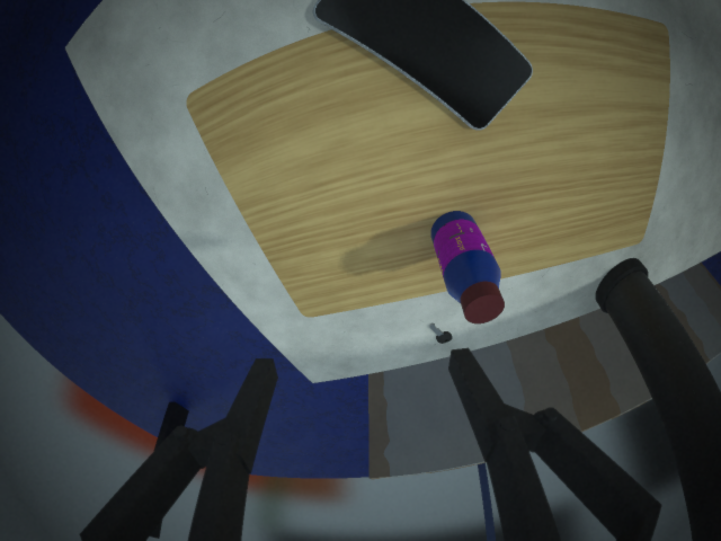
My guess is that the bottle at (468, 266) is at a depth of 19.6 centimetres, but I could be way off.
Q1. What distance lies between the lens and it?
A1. 20 centimetres.

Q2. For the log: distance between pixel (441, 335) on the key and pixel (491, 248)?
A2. 13.7 centimetres.

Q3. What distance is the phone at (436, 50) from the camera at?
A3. 15.8 centimetres.

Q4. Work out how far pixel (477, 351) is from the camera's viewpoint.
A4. 70 centimetres.

